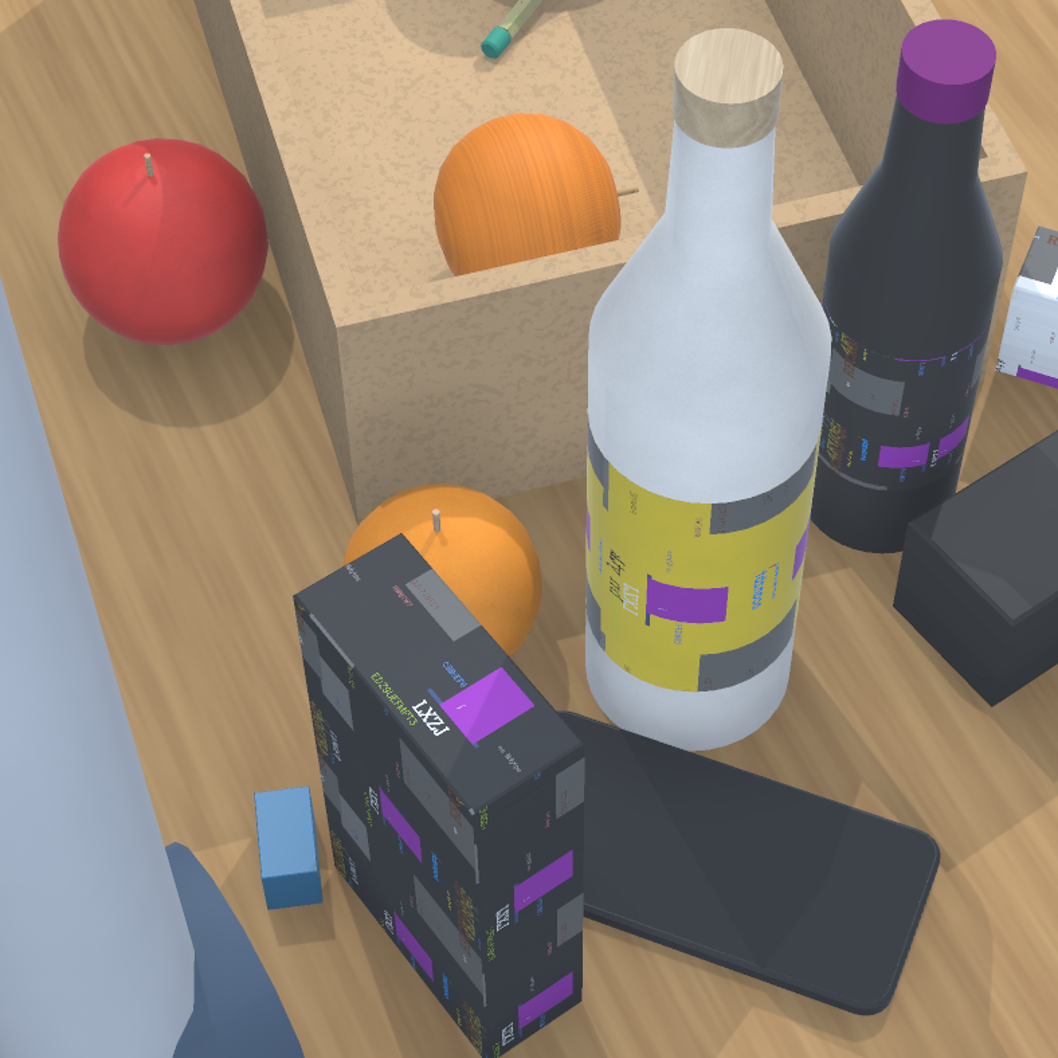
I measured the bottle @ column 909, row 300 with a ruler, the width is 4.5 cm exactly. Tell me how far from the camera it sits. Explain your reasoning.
Physical size = 4.5 cm (your figure)
Endpoints: (827, 269), (994, 302)
Size in pixels = √((994 − 827)² + (302 − 269)²) = 170 px
Focal length ≈ 2520 px
Depth = focal length × physical size ÷ size in pixels = 2520 × 4.5 ÷ 170 = 66.7 cm
